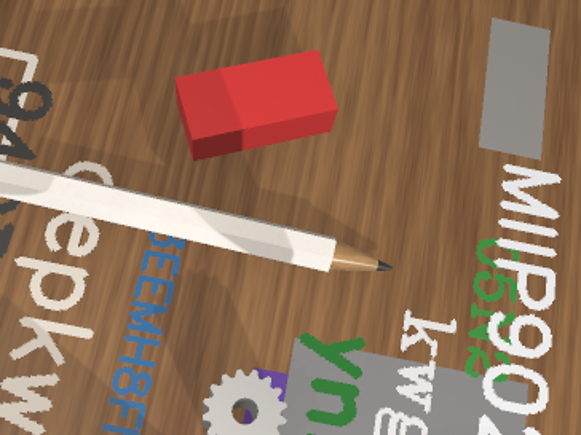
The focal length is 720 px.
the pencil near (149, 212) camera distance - 0.2 m
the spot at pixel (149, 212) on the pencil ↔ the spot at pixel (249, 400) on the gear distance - 0.06 m
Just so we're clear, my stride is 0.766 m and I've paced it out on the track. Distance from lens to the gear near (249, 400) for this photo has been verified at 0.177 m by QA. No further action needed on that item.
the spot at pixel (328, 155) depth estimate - 0.225 m
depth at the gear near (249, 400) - 0.177 m
